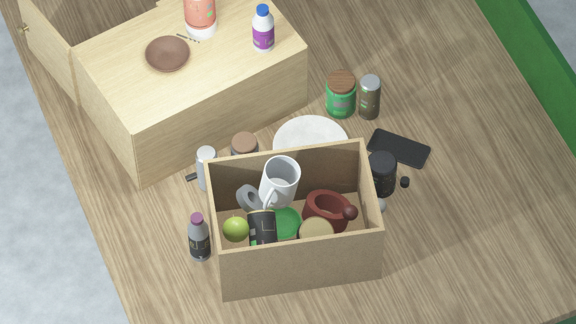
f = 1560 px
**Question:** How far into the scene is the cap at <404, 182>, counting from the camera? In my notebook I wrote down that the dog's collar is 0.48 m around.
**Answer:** 3.83 m

